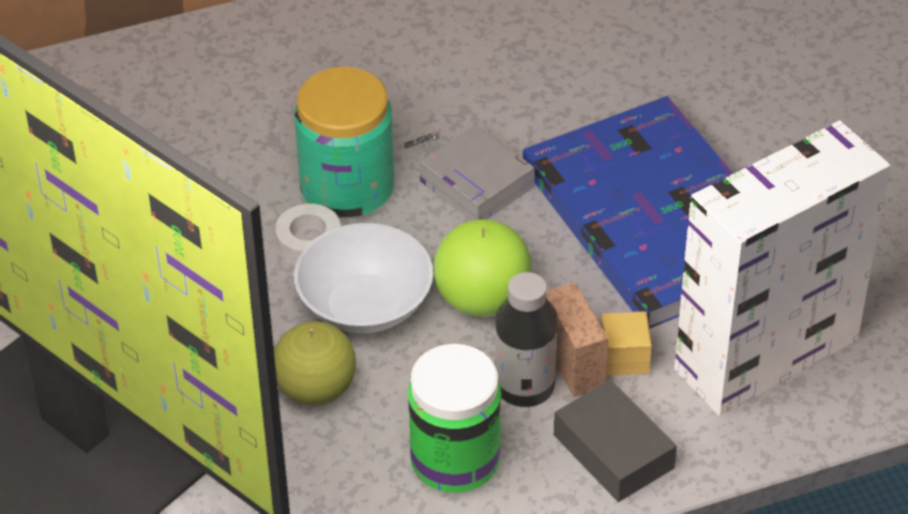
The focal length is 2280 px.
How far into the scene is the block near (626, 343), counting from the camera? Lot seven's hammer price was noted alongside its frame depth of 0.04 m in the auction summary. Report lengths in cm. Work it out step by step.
Physical span ≈ 5.1 cm
Opposite edges: (624, 313), (629, 374)
Span in the image = √((629 − 624)² + (374 − 313)²) = 61 px
Depth = focal length × physical span ÷ span in the image = 2280 × 5.1 ÷ 61 = 190.6 cm
